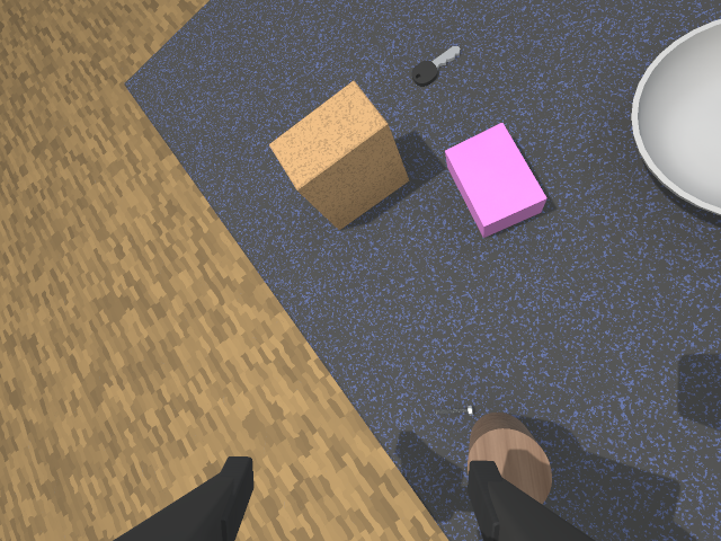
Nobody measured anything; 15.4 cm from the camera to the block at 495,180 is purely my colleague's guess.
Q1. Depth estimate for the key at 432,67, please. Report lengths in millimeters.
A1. roughly 296 mm

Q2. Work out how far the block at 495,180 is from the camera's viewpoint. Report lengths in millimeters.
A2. roughly 244 mm

